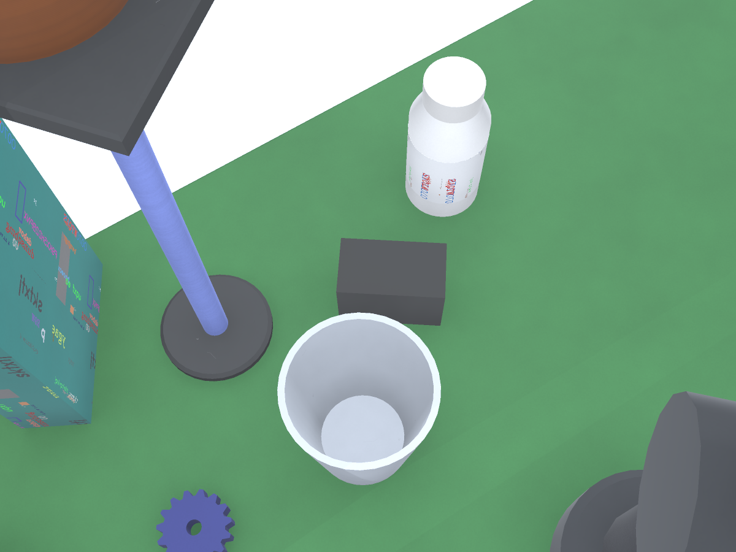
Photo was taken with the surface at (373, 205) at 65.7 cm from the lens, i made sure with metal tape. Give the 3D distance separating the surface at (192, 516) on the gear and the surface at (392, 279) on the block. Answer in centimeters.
20.3 cm

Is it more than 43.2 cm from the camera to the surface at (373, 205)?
Yep

